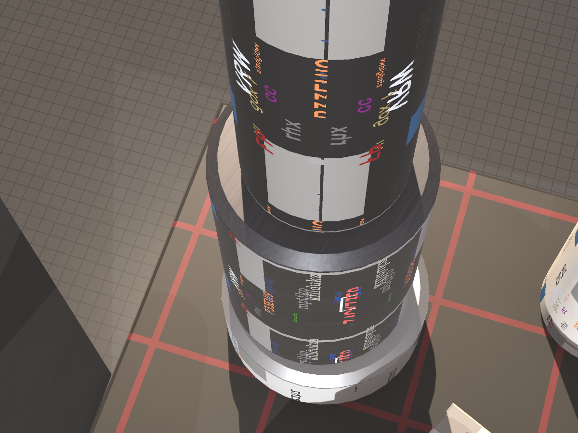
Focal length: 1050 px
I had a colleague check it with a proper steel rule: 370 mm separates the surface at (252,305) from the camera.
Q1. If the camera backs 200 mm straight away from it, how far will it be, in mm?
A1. 570 mm

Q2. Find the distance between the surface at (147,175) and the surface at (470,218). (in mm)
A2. 873 mm

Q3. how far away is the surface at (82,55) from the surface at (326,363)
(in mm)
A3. 1049 mm

